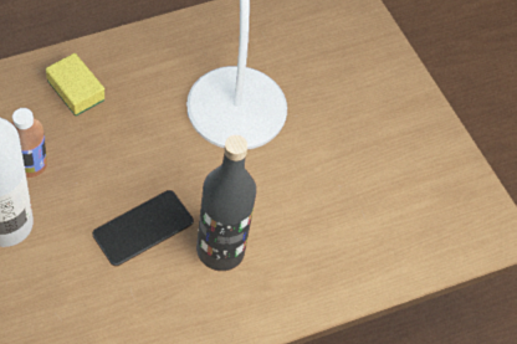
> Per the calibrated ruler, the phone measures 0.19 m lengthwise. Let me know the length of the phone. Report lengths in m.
0.19
